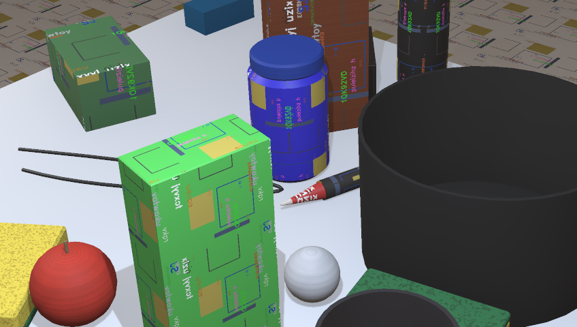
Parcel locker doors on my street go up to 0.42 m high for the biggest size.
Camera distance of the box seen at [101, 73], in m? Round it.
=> ~0.97 m
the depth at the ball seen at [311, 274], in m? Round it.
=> ~0.73 m
